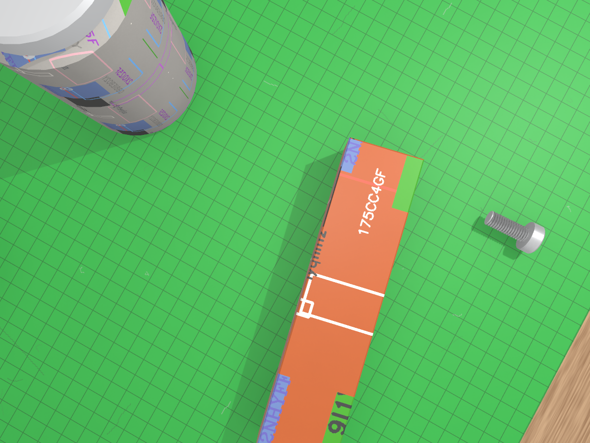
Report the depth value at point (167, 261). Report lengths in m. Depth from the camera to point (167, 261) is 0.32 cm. It looks closer to 0.319 m, so I'd double-check that 0.32 cm.
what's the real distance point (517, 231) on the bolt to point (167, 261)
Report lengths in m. About 0.224 m.
